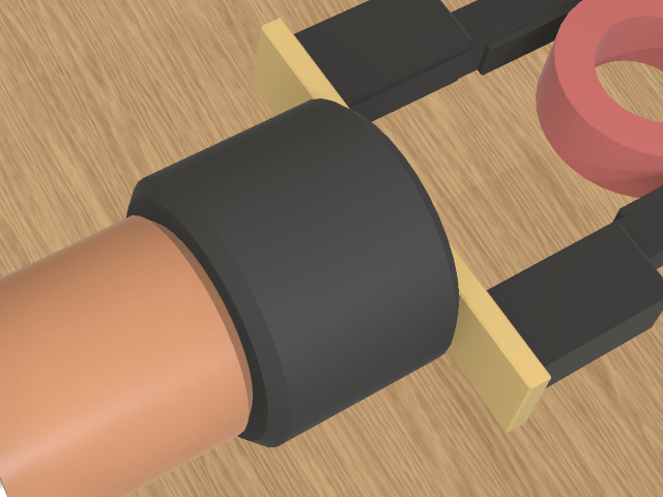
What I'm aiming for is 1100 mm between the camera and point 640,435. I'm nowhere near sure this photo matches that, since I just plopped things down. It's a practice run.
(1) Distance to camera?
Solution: Around 1507 mm.
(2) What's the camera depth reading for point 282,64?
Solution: Around 422 mm.
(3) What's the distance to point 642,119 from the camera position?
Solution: Around 428 mm.
